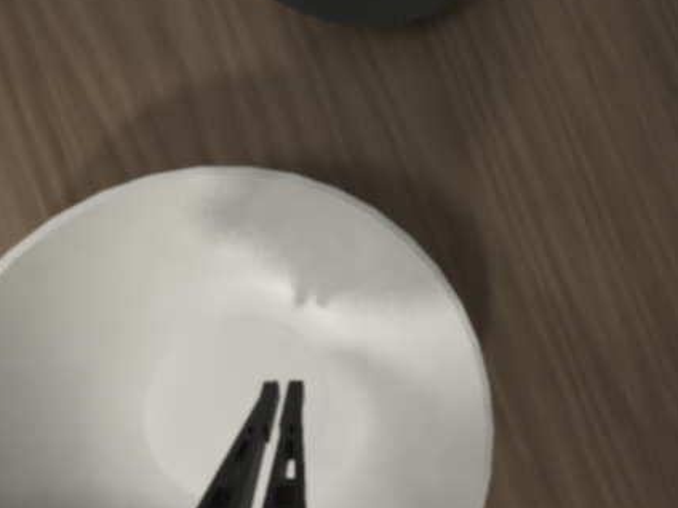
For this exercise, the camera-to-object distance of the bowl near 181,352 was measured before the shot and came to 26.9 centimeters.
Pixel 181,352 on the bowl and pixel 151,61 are 18.8 centimeters apart.
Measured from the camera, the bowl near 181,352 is 26.9 centimeters away.
